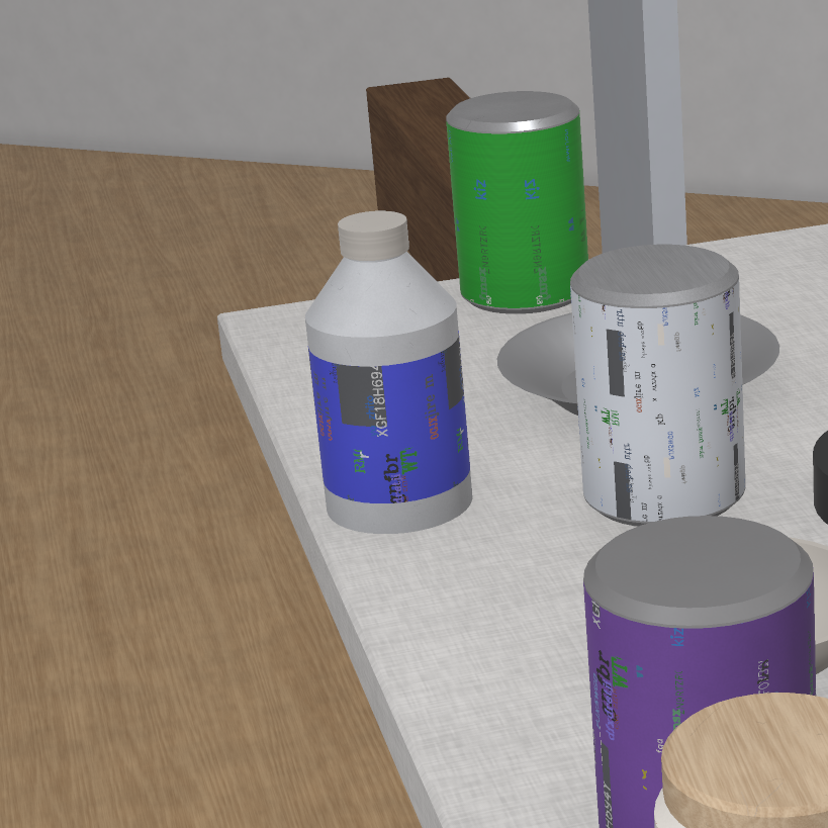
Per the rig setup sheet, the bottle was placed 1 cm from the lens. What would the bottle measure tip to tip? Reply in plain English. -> Roughly 14.3 cm at its longest.
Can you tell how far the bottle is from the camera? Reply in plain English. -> It looks closer to 98.2 cm, so I'd double-check that 1 cm.
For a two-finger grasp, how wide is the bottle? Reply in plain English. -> It's about 6.6 cm across.
